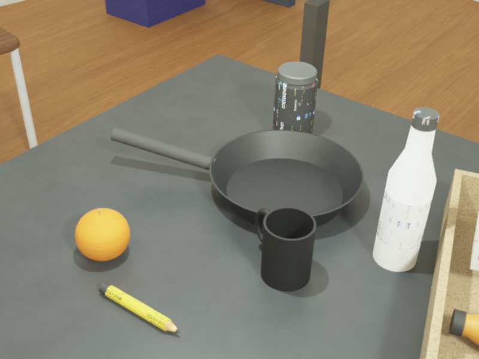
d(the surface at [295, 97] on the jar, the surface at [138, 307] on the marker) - 46 centimetres
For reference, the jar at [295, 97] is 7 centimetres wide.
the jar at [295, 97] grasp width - 7 centimetres
